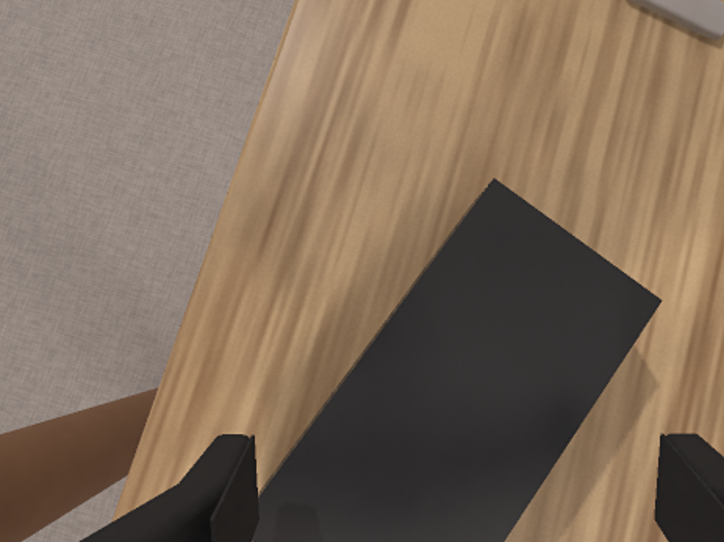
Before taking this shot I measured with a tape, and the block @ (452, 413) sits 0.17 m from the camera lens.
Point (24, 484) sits 0.554 m from the camera.
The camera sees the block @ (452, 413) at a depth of 0.17 m.
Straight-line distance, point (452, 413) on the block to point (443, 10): 0.149 m.
